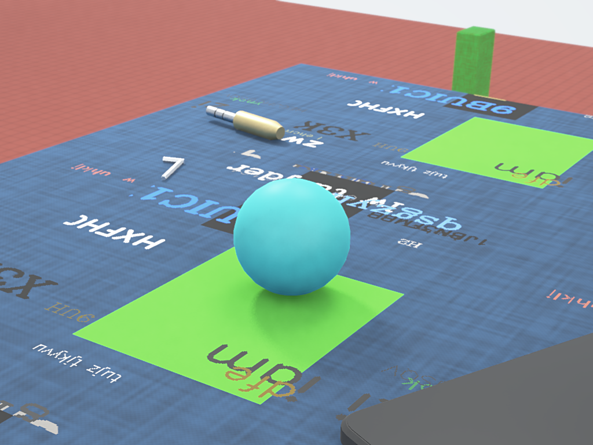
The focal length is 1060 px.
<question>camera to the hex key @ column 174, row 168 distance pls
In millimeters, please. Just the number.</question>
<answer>598</answer>
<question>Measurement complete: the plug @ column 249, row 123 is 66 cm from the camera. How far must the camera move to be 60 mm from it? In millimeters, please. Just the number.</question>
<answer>600</answer>
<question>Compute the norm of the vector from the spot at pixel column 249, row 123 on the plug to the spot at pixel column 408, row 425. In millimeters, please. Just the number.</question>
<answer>345</answer>
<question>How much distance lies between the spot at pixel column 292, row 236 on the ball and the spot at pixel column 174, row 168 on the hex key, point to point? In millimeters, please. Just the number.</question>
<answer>186</answer>
